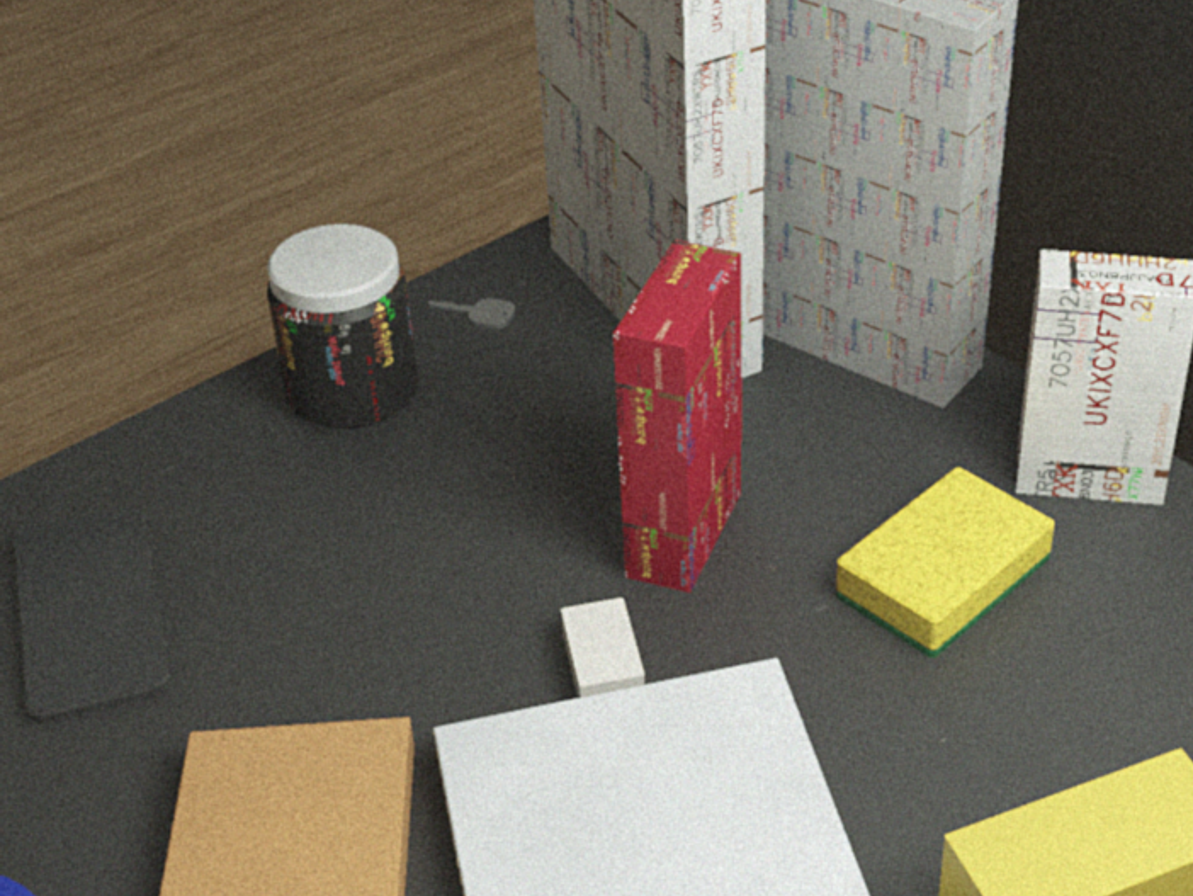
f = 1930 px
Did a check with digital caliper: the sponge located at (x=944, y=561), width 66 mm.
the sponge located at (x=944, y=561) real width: 66 mm
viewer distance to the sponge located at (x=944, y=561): 933 mm
